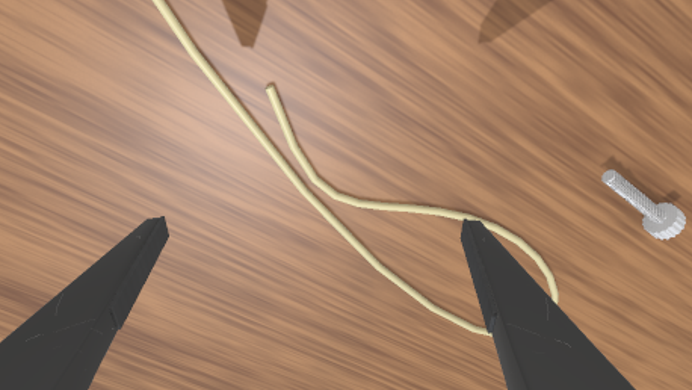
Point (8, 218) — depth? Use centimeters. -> ~20.7 cm
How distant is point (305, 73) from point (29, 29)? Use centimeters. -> ~9.3 cm
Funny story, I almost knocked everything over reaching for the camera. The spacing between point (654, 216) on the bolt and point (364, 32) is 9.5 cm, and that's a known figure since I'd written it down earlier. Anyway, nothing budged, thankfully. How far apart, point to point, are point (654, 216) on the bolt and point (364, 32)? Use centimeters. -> 9.5 cm
